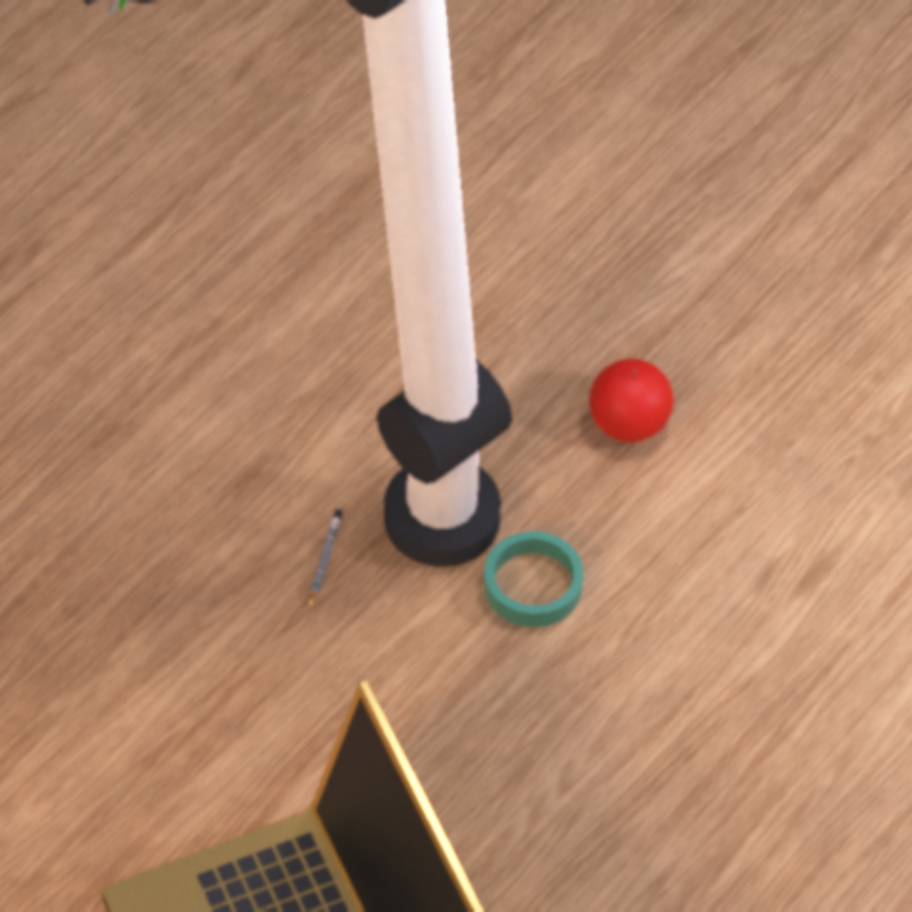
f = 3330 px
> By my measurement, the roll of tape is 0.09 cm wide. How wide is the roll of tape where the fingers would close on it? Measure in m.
It looks closer to 0.09 m, so I'd double-check that 0.09 cm.
